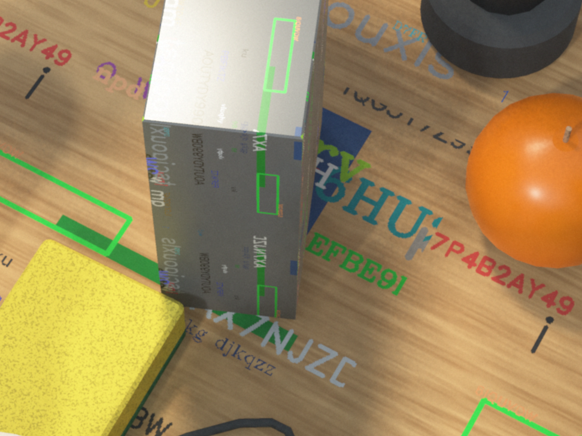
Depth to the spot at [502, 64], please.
90 cm

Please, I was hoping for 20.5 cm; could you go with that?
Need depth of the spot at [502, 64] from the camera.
90 cm

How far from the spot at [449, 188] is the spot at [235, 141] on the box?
19.8 cm

